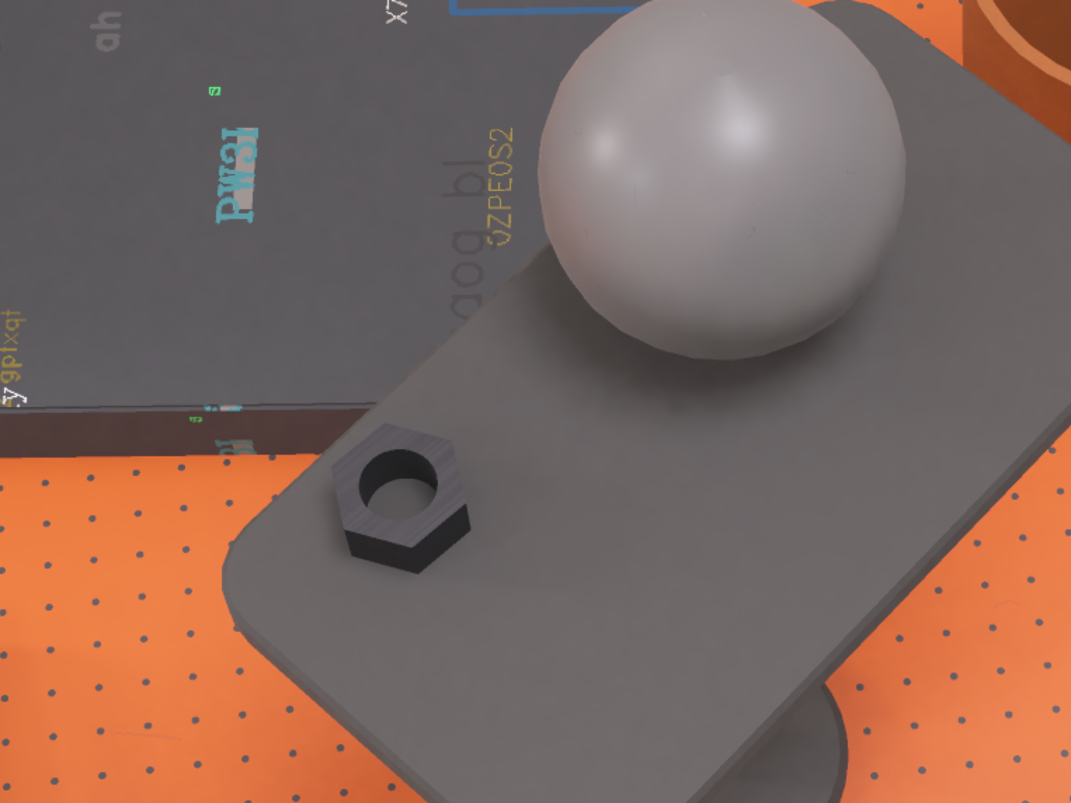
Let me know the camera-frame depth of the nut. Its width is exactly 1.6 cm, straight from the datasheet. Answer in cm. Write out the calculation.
Physical size ~ 1.6 cm (given)
Opposite edges: (340, 511), (461, 485)
Apparent size = sqrt((461 - 340)**2 + (511 - 485)**2) = 124 px
Focal length ~ 2630 px
Depth = focal length * physical size / apparent size = 2630 * 1.6 / 124 = 33.9 cm
